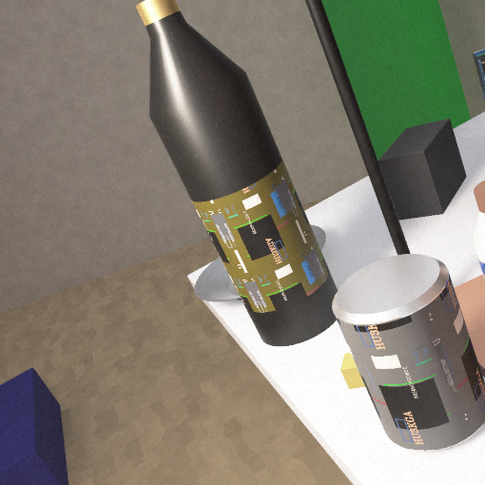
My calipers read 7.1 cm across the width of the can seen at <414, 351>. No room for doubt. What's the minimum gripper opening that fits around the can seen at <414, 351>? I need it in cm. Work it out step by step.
Real size ≈ 7.1 cm (from the question)
There's nothing to calculate: the width is 7.1 cm.
